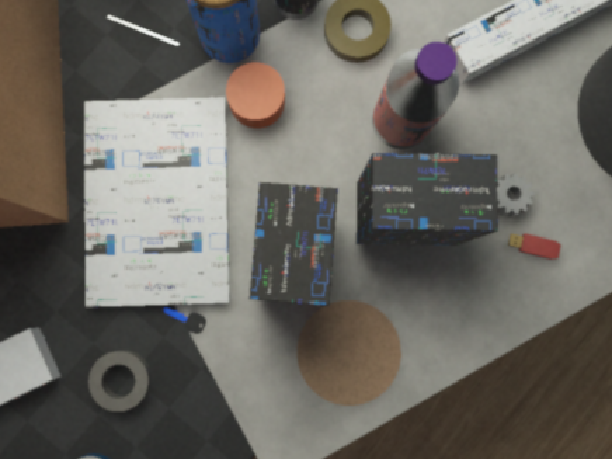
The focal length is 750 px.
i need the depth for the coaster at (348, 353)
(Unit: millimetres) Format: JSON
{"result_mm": 725}
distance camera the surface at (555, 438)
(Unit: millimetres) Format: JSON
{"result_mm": 1348}
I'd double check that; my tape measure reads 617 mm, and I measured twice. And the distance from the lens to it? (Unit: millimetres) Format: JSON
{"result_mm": 617}
